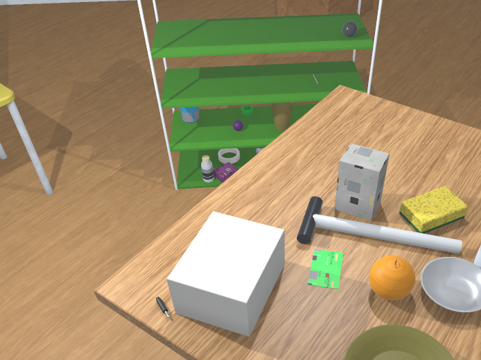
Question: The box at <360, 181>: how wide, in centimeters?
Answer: 8.7 centimetres

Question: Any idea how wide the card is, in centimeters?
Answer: 5.3 centimetres

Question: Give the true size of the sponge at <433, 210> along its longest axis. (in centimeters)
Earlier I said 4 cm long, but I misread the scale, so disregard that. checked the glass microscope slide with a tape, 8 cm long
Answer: 11.4 centimetres

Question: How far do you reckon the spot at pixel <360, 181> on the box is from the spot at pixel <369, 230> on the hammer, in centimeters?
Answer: 9.3 centimetres

